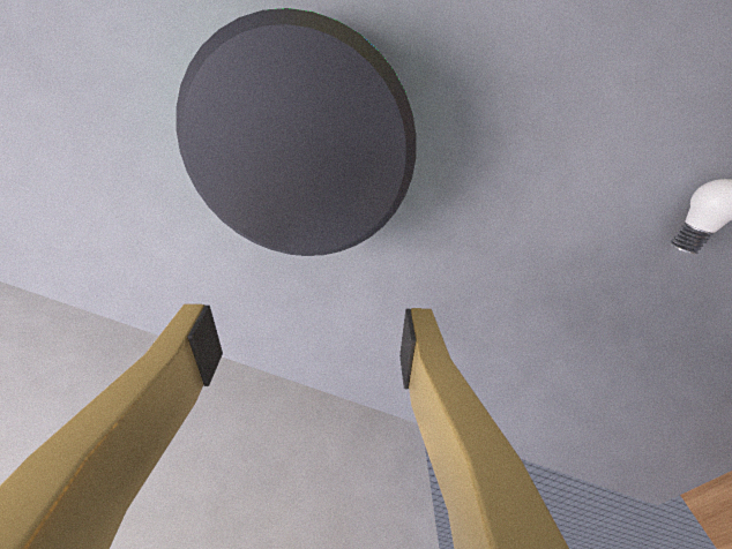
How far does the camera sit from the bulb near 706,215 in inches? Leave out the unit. 6.3
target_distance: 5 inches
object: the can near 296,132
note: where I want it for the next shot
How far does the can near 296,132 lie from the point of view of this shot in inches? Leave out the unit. 4.7
